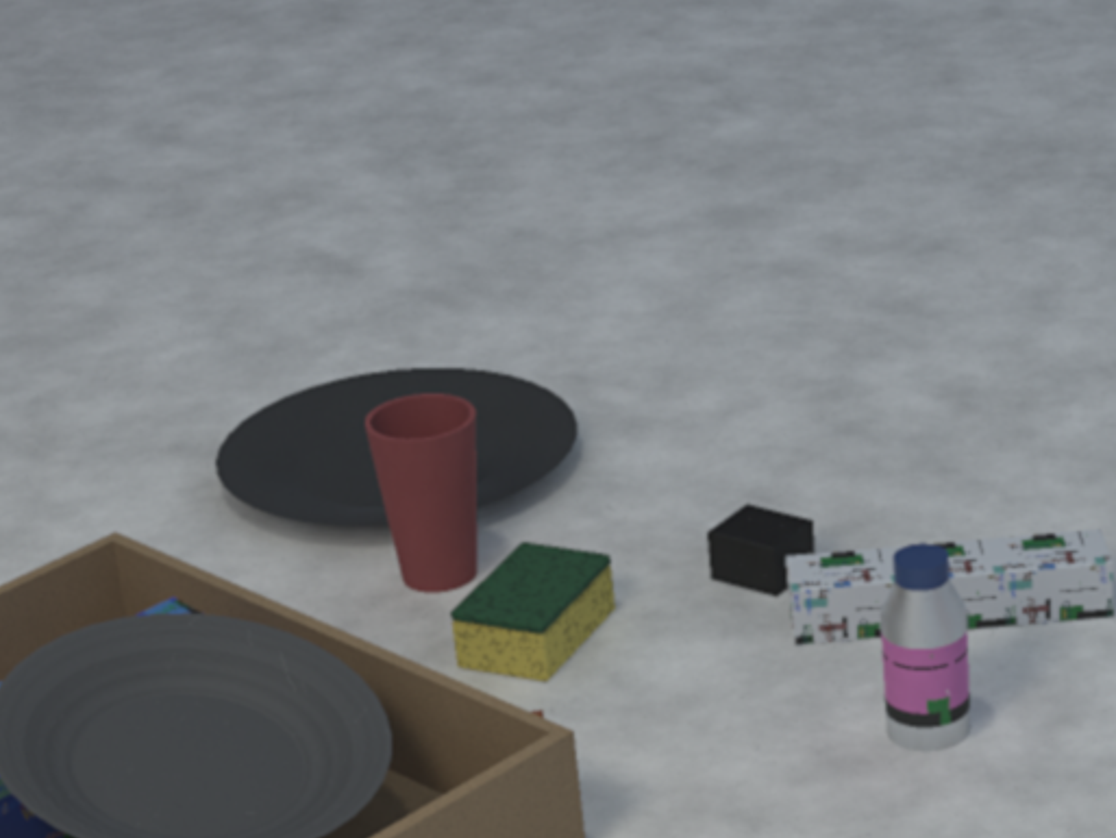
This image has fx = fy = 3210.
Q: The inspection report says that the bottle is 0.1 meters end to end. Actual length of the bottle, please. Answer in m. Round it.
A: 0.1
